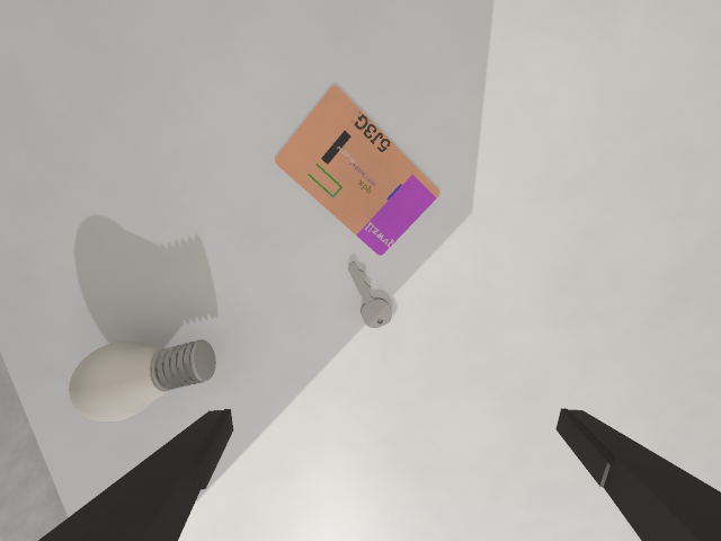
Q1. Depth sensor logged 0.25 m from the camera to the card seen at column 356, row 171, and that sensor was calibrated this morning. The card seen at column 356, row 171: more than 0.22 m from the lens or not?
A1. Yes.

